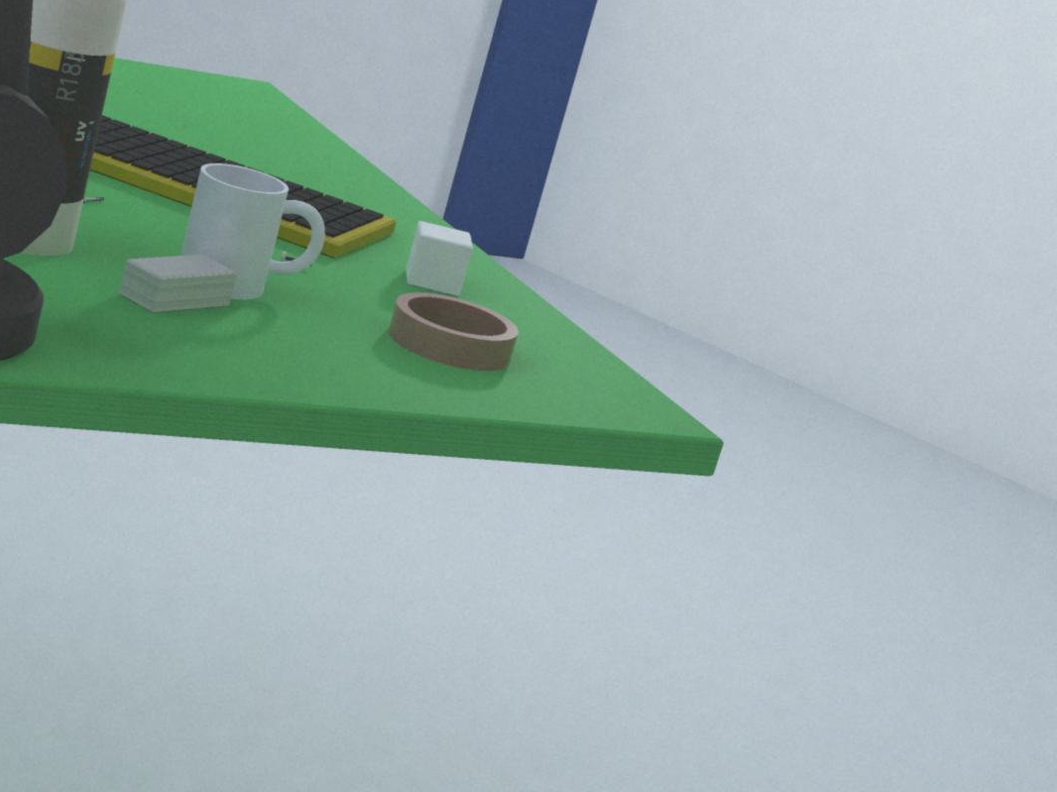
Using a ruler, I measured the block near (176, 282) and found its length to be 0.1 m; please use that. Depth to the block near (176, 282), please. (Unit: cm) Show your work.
True size ≈ 10.0 cm (from the question)
Opposite edges: (120, 287), (234, 279)
Size in the image = √((234 − 120)² + (287 − 279)²) = 114 px
Focal length ≈ 2250 px
Distance from the camera = focal length × true size / size in the image = 2250 × 10.0 / 114 = 197.4 cm
